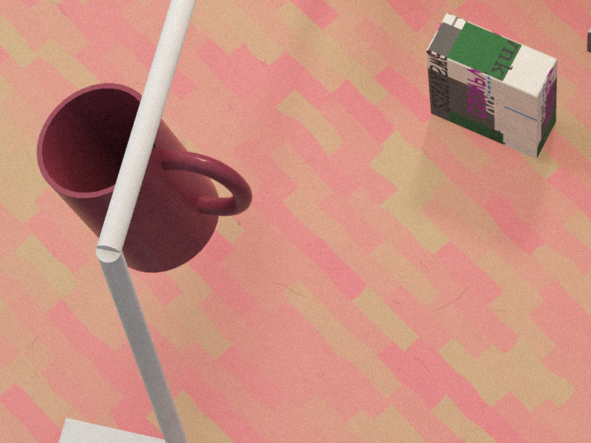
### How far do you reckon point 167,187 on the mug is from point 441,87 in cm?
34 centimeters.

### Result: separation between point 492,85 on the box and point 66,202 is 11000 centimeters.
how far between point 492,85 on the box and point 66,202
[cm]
Roughly 35 centimeters. The 11000 centimeters figure must have the wrong number or unit.

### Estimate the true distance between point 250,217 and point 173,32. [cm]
37 centimeters.

